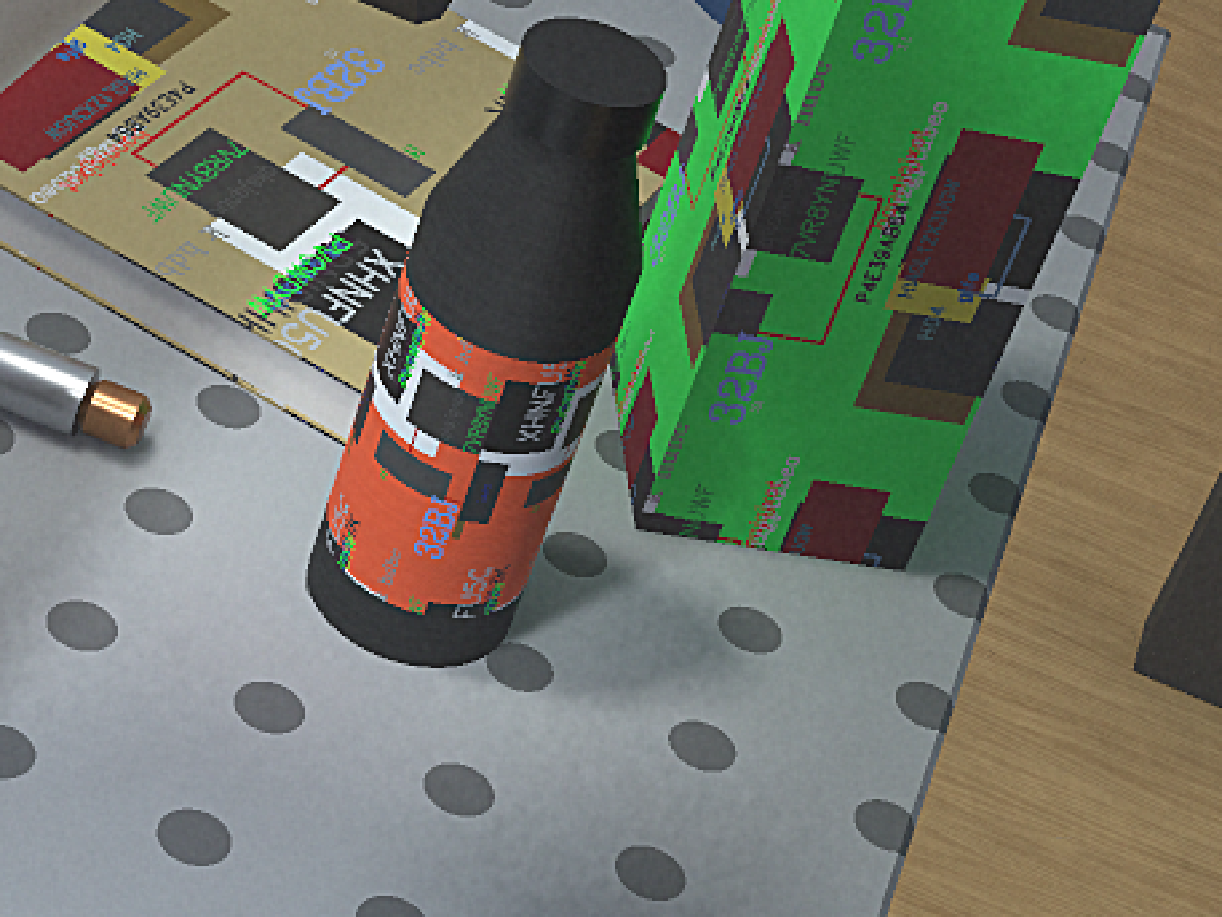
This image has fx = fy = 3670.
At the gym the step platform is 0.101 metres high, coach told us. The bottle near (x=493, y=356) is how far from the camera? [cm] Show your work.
Actual span ≈ 4.6 cm
Edges: (390, 306), (603, 377)
Apparent span = √((603 − 390)² + (377 − 306)²) = 225 px
Depth = focal length × actual span ÷ apparent span = 3670 × 4.6 ÷ 225 = 75.0 cm
